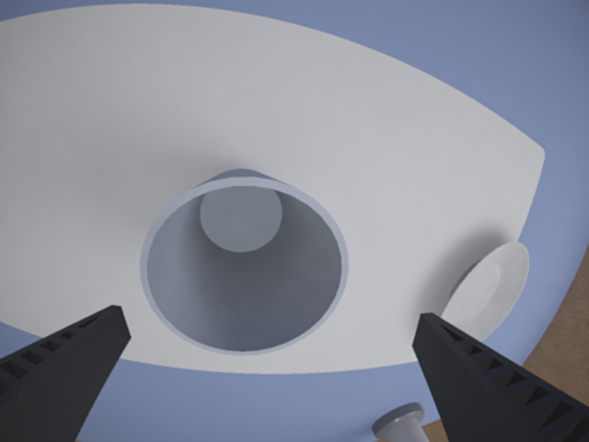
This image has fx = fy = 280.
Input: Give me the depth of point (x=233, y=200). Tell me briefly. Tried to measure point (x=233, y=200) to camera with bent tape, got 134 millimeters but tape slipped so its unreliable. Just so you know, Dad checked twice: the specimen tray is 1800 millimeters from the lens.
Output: The distance from the camera to point (x=233, y=200) is 167 millimeters.
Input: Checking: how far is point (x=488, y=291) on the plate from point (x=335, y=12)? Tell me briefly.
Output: From point (x=488, y=291) on the plate to point (x=335, y=12) it is 320 millimeters.
